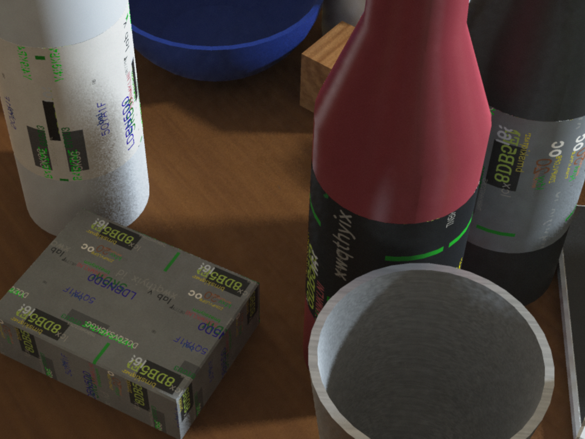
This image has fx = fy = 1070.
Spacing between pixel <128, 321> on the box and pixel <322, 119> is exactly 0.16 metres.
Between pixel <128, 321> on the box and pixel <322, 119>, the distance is 0.16 metres.
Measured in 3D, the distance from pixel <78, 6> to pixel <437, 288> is 0.206 metres.
